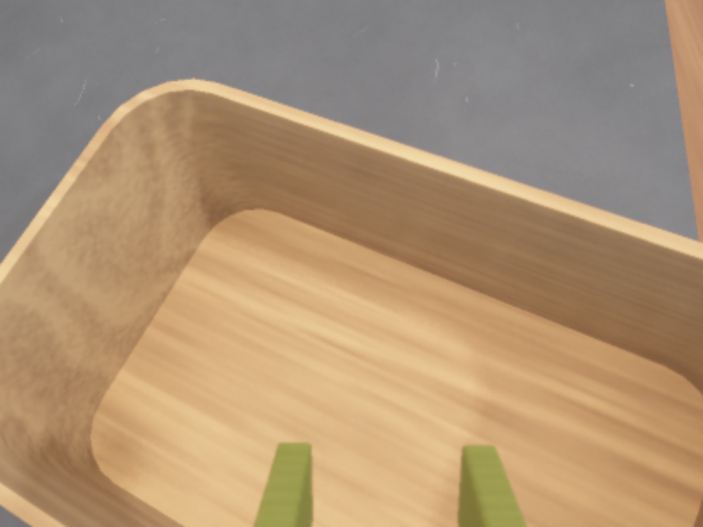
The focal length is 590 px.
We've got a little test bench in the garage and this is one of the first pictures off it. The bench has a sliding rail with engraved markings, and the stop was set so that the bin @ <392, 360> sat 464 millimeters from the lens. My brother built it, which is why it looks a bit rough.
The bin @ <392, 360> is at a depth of 464 millimeters.
